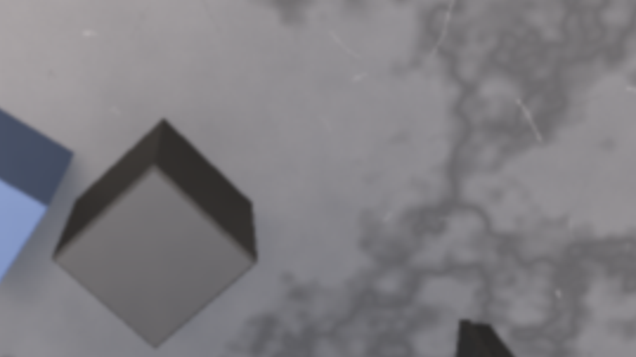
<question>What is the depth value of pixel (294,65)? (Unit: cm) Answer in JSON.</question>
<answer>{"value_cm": 17}</answer>
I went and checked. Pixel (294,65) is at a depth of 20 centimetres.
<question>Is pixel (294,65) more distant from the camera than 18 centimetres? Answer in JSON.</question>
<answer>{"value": true}</answer>
